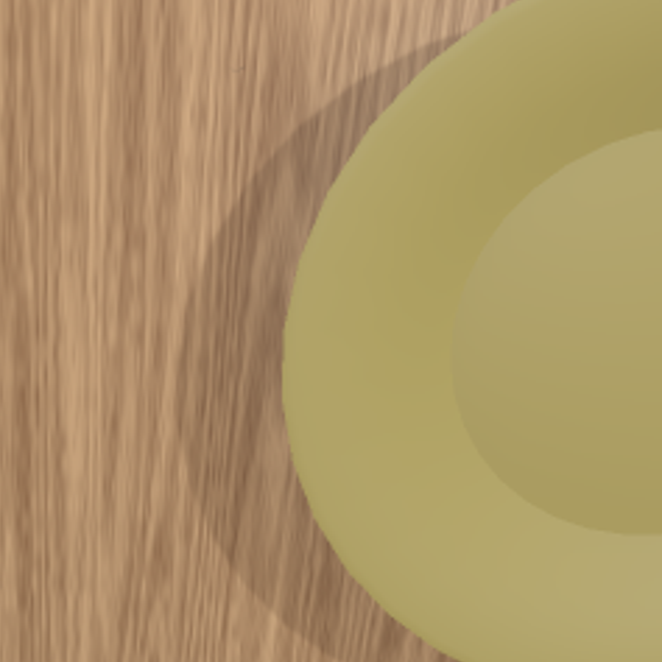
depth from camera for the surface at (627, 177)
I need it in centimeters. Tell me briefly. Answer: 21.9 cm or so.
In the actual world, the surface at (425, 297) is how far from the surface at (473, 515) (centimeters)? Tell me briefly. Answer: Estimated: 6.3 cm.
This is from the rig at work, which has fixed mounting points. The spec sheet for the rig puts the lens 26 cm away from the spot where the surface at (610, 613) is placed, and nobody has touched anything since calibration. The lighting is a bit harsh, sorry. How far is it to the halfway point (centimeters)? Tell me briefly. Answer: Going by the figure you gave, it's 13 cm.
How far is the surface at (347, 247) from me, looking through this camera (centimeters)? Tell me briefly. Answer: The depth is 21 cm.
